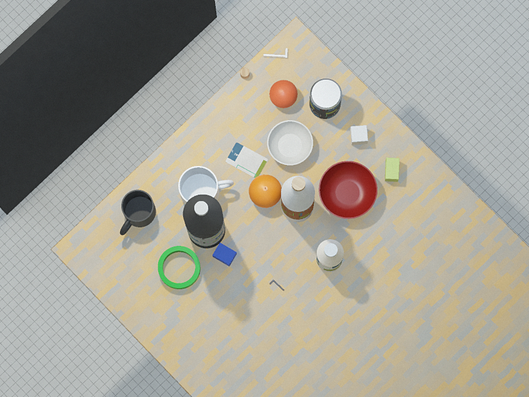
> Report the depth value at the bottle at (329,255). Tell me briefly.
Measured from the camera, the bottle at (329,255) is 4.25 m away.
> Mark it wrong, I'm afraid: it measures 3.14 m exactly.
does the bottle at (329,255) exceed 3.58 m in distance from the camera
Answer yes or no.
no
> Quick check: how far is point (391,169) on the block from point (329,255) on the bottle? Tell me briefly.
Between point (391,169) on the block and point (329,255) on the bottle, the distance is 0.21 m.
